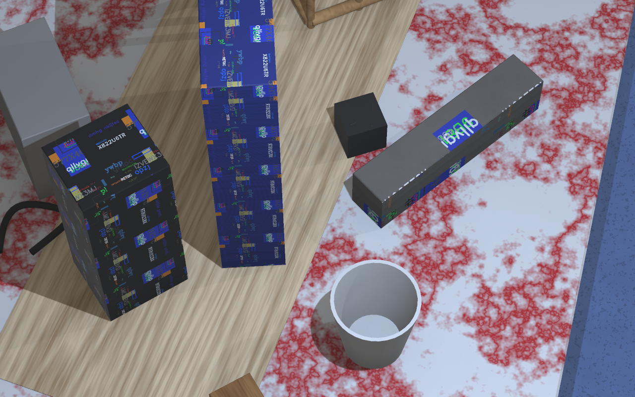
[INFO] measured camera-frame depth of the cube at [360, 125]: 144 centimeters.
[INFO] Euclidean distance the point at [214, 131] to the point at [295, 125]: 27 centimeters.
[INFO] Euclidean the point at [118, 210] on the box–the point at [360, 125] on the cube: 27 centimeters.
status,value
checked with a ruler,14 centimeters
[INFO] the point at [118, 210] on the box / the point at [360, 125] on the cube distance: 14 centimeters.
